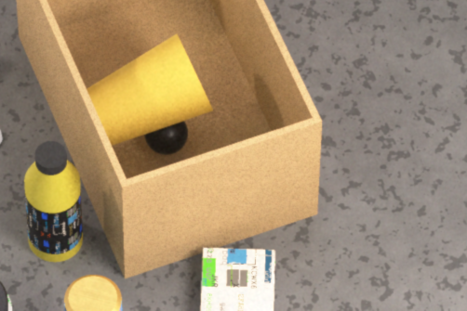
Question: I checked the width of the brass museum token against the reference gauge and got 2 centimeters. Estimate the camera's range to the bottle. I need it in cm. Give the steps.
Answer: Real size ≈ 5.1 cm
Edge pixels: (26, 202), (80, 200)
Size in pixels = sqrt((80 - 26)^2 + (202 - 200)^2) = 54 px
Focal length ≈ 3990 px
Depth = focal length * real size / size in pixels = 3990 * 5.1 / 54 = 376.8 cm
